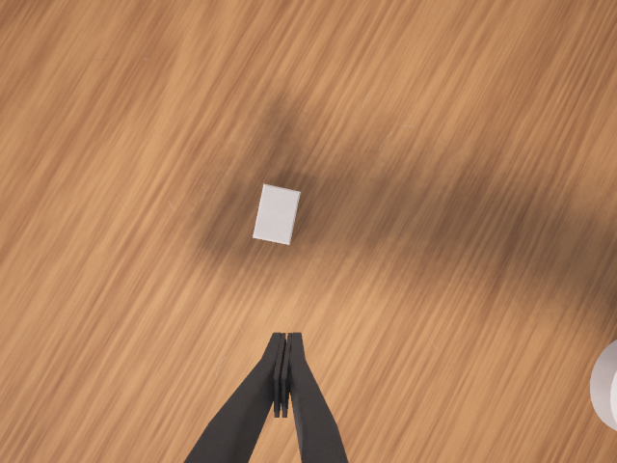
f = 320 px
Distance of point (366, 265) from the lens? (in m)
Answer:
0.25 m
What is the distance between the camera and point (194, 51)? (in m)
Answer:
0.23 m
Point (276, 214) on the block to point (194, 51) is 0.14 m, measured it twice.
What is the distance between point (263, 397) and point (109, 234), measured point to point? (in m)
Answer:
0.2 m
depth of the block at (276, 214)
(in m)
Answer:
0.24 m
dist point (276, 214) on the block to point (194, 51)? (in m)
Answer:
0.14 m
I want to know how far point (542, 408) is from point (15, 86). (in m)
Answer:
0.5 m
